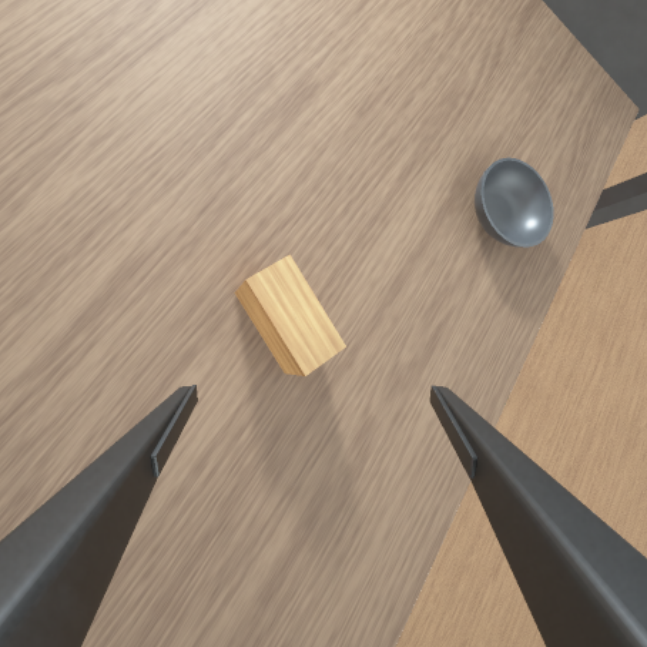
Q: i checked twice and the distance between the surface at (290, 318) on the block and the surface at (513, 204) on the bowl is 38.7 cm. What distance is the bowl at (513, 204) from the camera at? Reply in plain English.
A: 52.9 cm from the camera.
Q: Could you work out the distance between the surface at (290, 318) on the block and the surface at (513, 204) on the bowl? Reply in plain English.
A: From what you told me, 38.7 cm.
